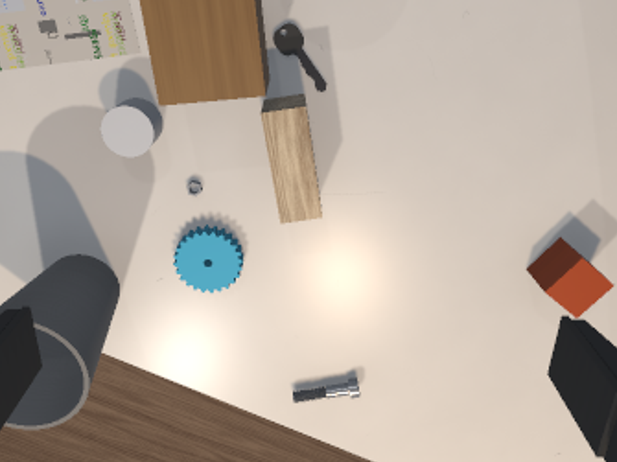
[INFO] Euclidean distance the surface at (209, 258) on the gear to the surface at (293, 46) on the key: 16 cm
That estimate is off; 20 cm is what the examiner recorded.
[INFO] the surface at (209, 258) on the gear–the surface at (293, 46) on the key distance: 20 cm
